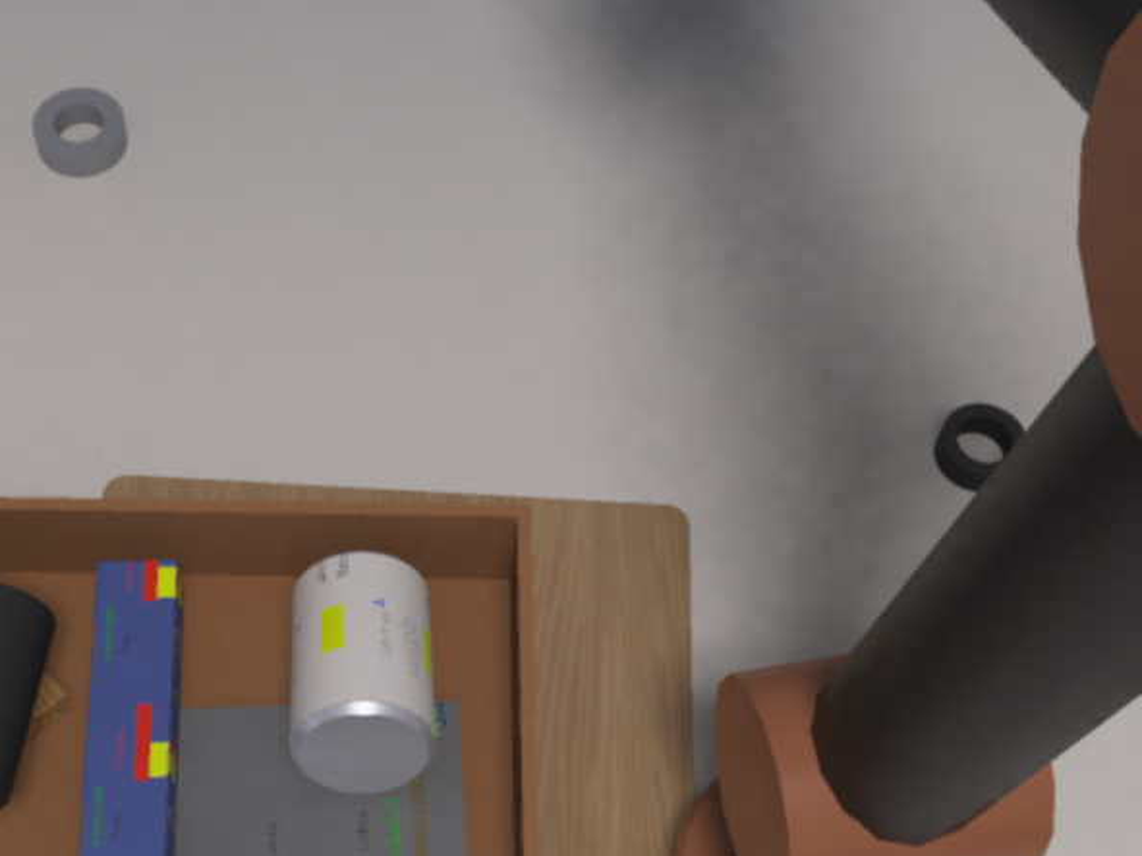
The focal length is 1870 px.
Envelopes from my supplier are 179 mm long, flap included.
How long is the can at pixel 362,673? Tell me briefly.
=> Roughly 126 mm at its longest.
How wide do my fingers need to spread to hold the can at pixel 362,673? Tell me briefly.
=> Probably around 71 mm.
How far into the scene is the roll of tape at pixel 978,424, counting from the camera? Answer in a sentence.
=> I'd say 1108 mm.
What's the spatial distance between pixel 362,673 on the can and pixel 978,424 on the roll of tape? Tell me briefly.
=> Approximately 425 mm.
